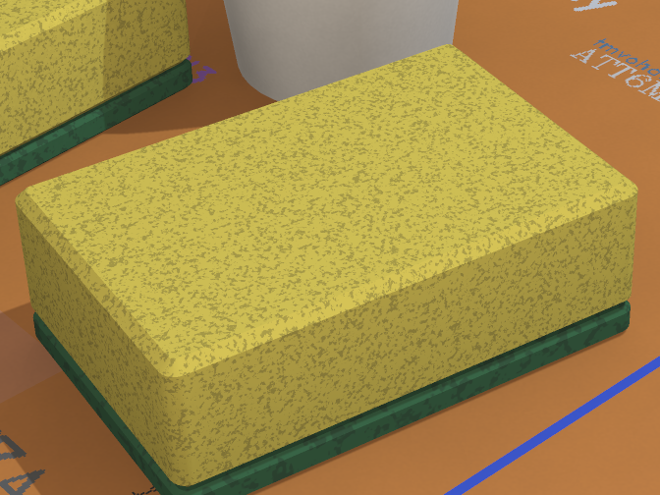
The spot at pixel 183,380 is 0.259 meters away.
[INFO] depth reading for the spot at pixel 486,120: 0.301 meters
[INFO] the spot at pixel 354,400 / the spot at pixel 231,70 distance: 0.107 meters
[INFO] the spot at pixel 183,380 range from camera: 0.259 meters
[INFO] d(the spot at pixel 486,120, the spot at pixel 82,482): 0.08 meters
